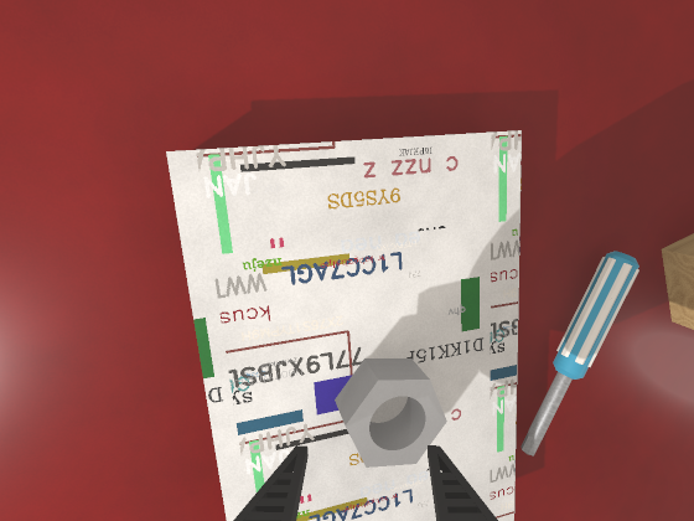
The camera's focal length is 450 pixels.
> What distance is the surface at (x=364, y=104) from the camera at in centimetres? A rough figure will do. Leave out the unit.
20
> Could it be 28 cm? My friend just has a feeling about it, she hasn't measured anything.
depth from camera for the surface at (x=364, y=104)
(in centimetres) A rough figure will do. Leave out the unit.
20
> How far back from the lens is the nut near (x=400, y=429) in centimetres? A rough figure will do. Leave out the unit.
20
